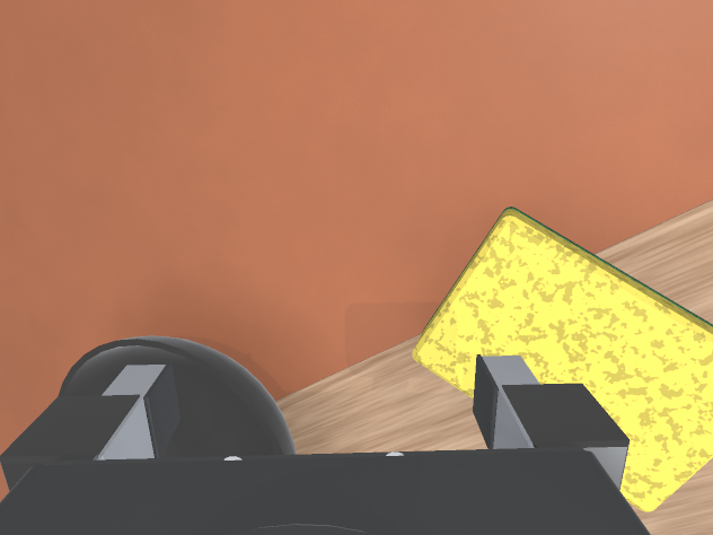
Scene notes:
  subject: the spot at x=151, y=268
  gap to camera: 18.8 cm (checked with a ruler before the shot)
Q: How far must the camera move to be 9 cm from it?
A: 9.8 cm.
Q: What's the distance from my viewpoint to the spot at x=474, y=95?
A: ~13.7 cm.
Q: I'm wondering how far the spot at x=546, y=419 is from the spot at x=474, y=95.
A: ~9 cm.
